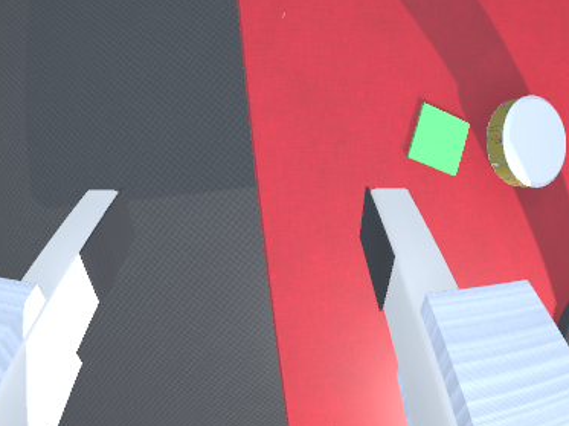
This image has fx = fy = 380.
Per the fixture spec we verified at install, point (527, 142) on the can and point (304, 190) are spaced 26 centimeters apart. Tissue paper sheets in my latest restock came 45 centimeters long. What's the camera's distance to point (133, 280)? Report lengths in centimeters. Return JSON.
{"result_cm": 122}
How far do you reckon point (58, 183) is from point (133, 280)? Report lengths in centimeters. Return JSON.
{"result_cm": 43}
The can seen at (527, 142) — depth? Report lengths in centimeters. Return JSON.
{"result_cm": 36}
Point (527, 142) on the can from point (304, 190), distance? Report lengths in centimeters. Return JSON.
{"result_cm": 26}
